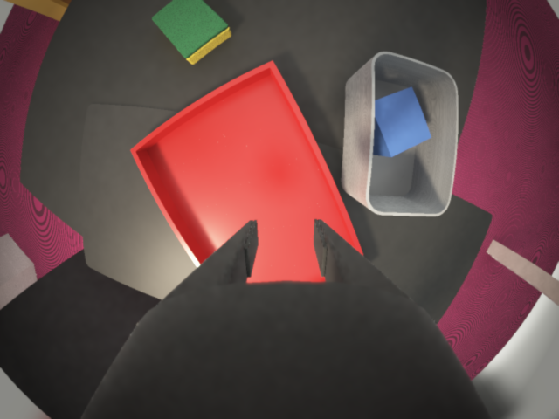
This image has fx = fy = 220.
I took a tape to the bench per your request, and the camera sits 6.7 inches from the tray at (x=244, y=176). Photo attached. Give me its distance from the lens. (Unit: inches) 6.7 inches
